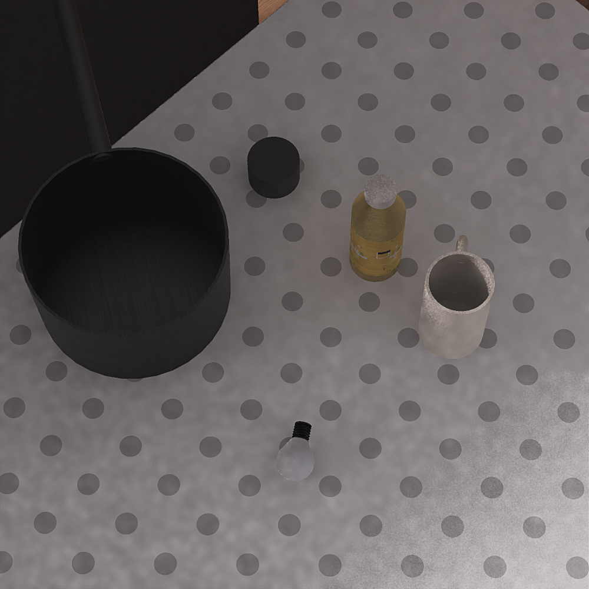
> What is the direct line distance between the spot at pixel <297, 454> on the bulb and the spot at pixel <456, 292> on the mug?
around 0.2 meters
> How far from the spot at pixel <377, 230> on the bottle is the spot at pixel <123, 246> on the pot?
around 0.3 meters
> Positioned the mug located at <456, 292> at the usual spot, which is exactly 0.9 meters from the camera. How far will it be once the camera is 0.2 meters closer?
0.7 meters
